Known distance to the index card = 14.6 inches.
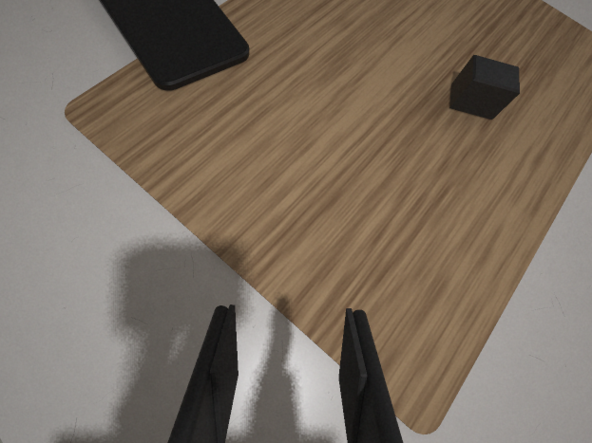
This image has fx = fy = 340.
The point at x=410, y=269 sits 8.4 inches from the camera.
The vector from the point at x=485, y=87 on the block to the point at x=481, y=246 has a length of 4.4 inches.
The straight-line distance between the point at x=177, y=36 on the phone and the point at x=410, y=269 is 9.1 inches.
